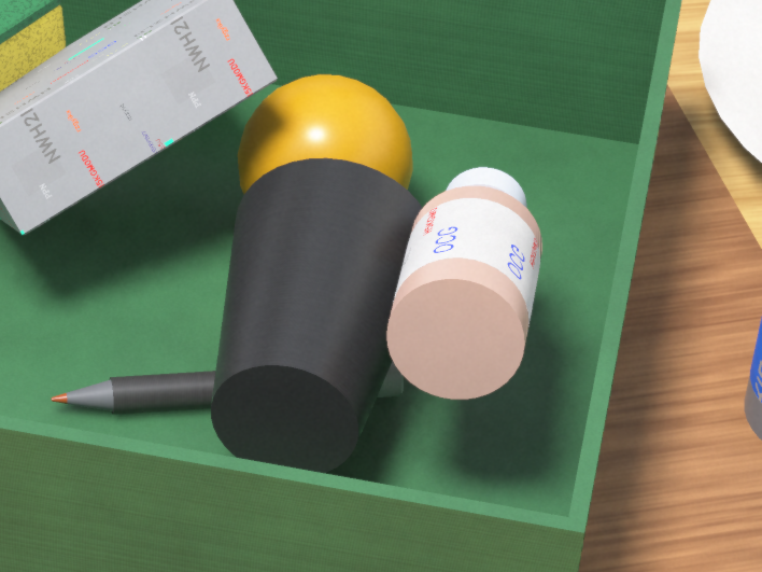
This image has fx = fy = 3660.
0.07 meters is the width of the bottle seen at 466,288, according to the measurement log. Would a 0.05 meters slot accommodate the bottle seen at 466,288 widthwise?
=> no
